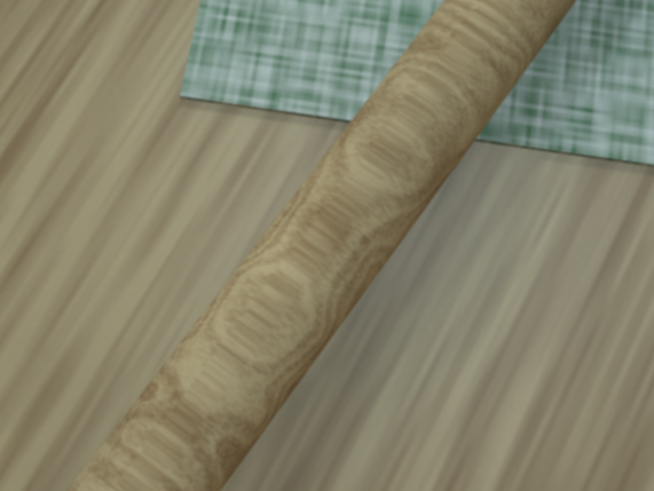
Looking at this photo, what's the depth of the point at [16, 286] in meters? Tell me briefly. Estimated at 0.26 metres.
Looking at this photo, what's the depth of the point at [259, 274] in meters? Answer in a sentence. The point at [259, 274] sits about 0.234 metres away.
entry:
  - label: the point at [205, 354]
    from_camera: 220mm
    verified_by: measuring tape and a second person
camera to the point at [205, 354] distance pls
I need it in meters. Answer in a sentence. It's 0.22 metres away.
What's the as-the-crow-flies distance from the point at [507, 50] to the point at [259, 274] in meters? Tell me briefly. 0.071 metres
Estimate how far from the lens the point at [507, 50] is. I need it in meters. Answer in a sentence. The depth is 0.241 metres.
